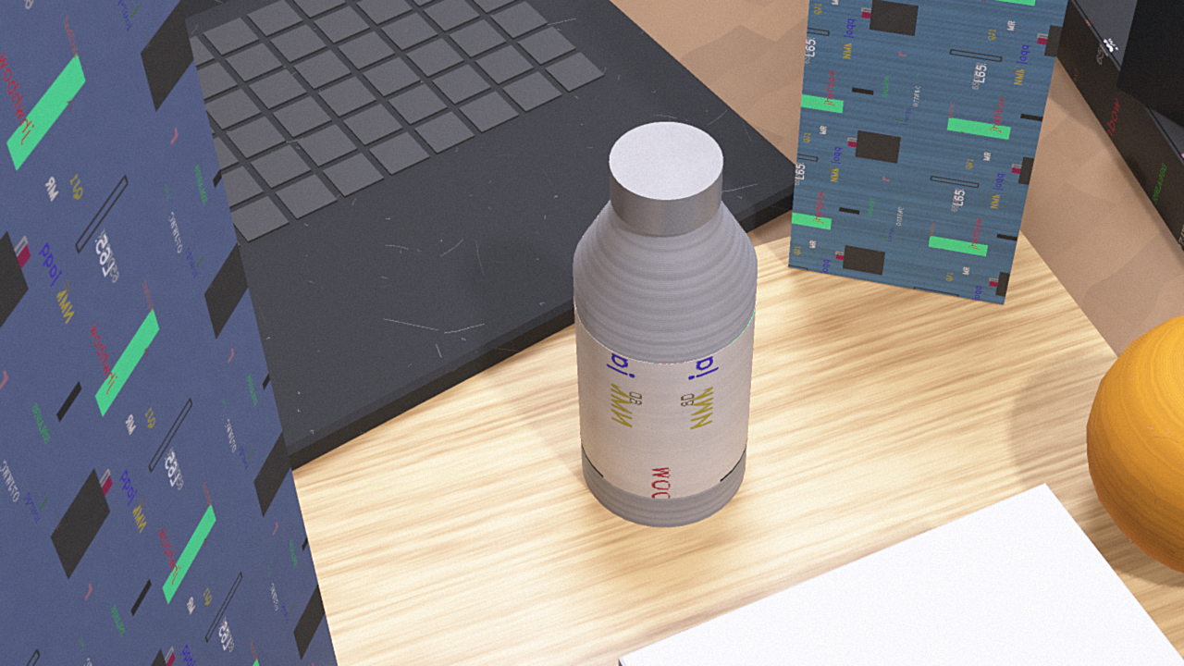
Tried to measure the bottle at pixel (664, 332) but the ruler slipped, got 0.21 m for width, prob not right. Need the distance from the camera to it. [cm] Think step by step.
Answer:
Real size ≈ 5.0 cm
Endpoints: (575, 325), (754, 325)
Apparent size = 754 − 575 = 179 px
Focal length ≈ 1850 px
Distance = focal length × real size ÷ apparent size = 1850 × 5.0 ÷ 179 = 51.7 cm
